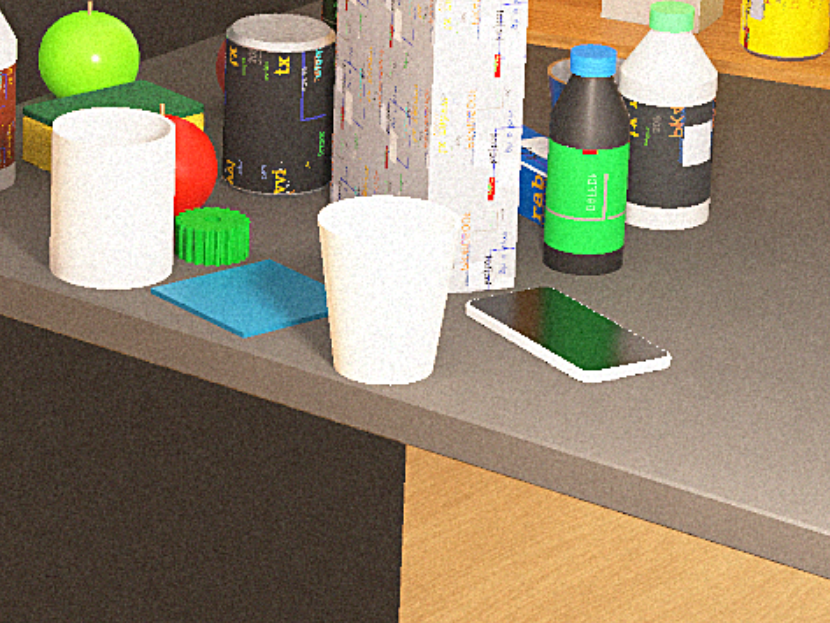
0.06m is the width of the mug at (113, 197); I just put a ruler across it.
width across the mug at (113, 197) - 0.06m
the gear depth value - 2.53m
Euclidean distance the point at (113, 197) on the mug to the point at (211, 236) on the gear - 0.07m
